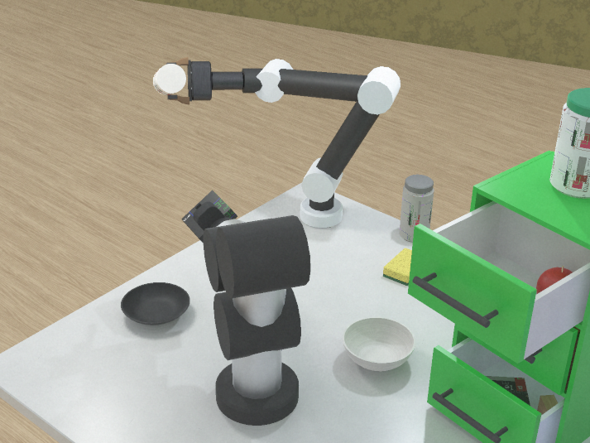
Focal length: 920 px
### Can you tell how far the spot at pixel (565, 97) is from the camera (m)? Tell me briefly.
Roughly 4.63 m from the viewpoint.

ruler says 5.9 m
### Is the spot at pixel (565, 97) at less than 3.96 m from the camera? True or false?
false

